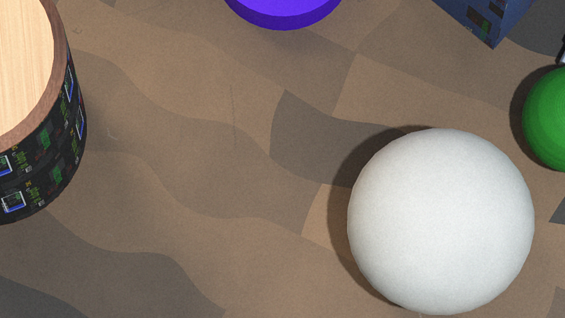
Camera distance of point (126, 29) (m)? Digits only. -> 1.028
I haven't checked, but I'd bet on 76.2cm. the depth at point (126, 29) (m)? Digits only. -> 1.028
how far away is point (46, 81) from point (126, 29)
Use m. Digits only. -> 0.123
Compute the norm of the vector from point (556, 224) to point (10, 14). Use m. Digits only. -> 0.226
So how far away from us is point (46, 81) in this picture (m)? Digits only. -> 0.909
